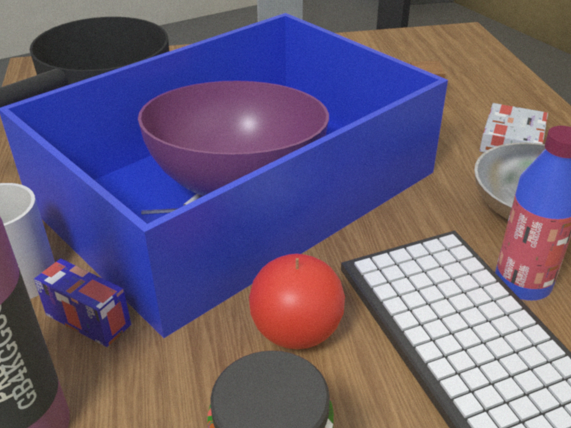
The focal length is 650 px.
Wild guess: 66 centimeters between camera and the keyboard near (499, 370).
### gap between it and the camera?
52 centimeters

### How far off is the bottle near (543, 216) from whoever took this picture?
54.7 centimeters

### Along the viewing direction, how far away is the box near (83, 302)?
54.5 centimeters

